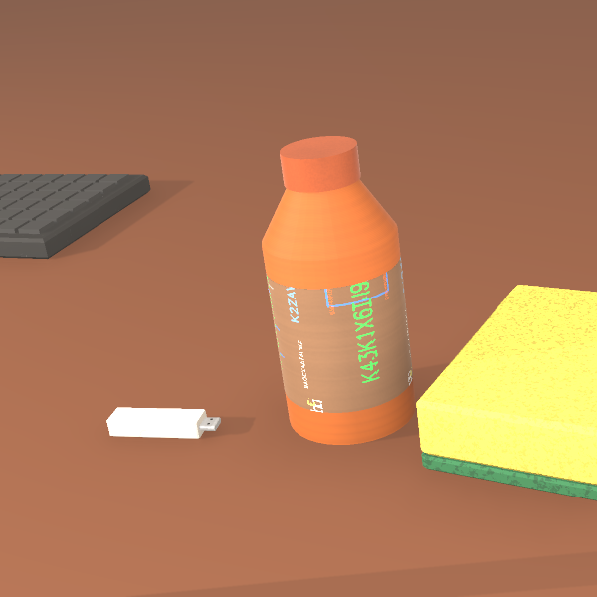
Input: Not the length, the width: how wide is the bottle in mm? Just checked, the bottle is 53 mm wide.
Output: 53
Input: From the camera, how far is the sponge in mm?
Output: 387
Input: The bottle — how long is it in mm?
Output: 123
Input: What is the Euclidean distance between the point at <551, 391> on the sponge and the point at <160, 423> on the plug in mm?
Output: 166
